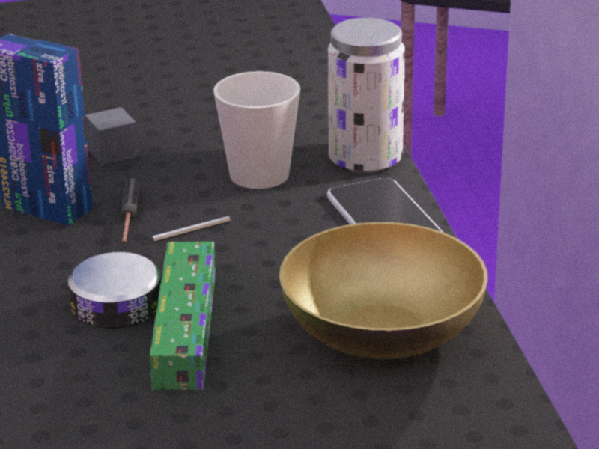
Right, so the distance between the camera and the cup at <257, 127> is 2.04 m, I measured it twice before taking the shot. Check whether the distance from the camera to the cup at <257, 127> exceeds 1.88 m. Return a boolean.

True

